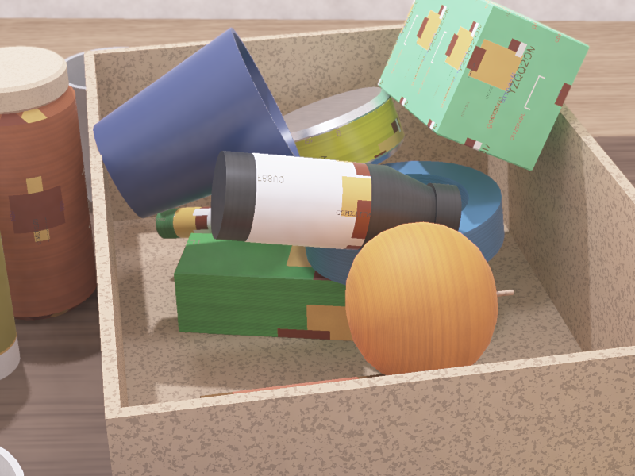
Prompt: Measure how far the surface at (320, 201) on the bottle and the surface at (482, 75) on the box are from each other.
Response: 11.5 cm

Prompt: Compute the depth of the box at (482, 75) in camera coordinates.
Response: 70.1 cm

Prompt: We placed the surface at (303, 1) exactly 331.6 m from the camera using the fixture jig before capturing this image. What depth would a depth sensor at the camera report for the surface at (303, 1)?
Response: 331.6 m can't be right. It looks like about 331.6 cm.

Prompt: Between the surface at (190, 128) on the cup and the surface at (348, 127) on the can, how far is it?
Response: 11.3 cm

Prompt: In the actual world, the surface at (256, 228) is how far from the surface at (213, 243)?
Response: 12.3 cm

